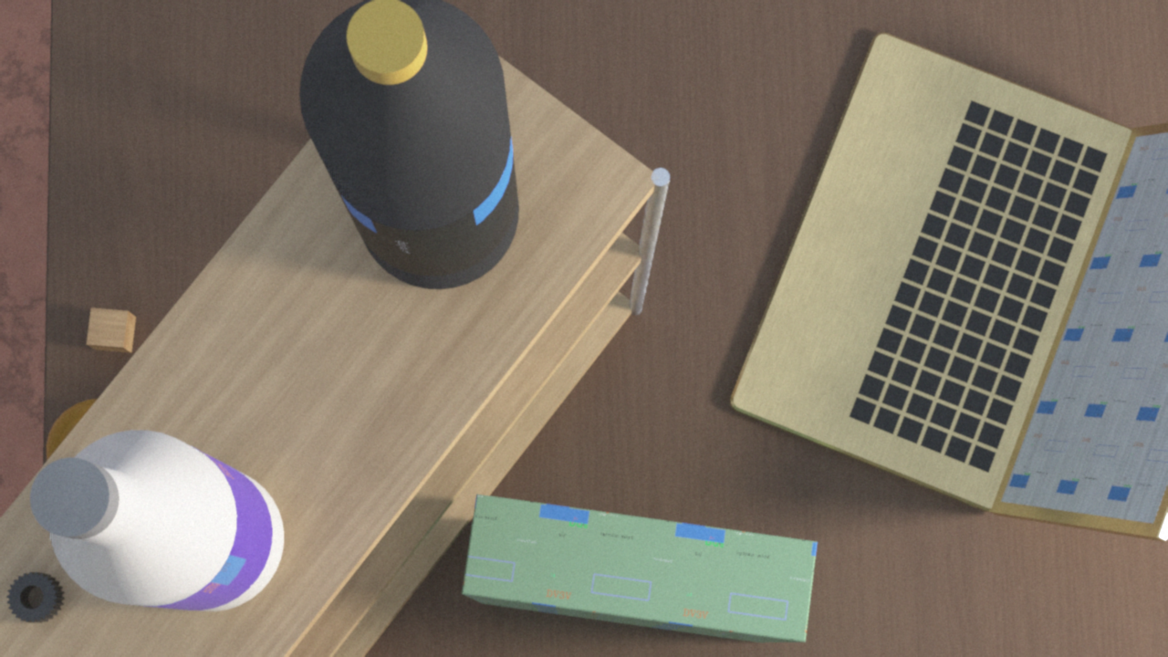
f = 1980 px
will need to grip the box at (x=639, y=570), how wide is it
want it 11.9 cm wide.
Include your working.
Depth ≈ 118.6 cm
Endpoints: (632, 624), (647, 519)
Size in pixels = √((647 − 632)² + (624 − 519)²) = 106 px
Physical size = depth × size in pixels ÷ focal length = 118.6 × 106 ÷ 1980 = 6.3 cm
